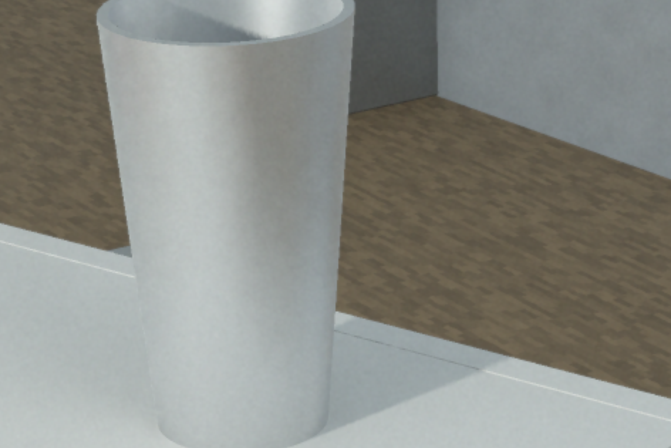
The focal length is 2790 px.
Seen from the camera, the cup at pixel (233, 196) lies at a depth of 70.1 centimeters.
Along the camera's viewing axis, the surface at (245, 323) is 71.6 centimeters out.
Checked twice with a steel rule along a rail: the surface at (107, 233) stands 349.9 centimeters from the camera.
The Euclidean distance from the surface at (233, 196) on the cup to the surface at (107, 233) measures 281 centimeters.
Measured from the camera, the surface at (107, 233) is 349.9 centimeters away.
